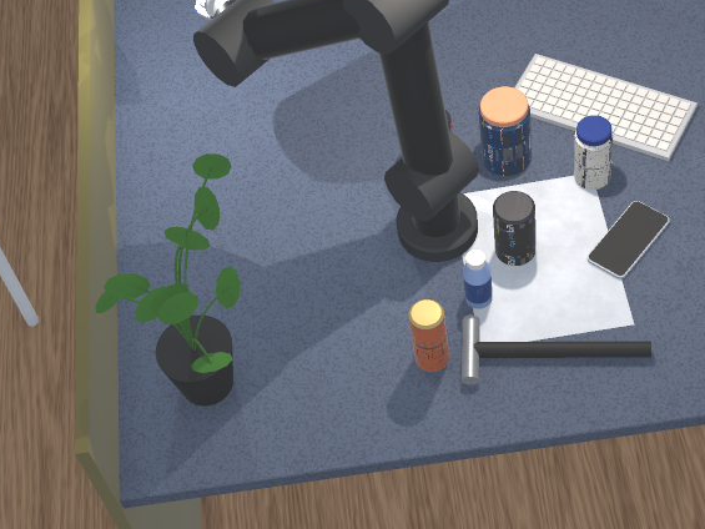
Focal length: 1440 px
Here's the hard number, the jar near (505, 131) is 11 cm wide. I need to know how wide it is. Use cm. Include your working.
Physical size ≈ 11.0 cm (your figure)
So the width is 11.0 cm.
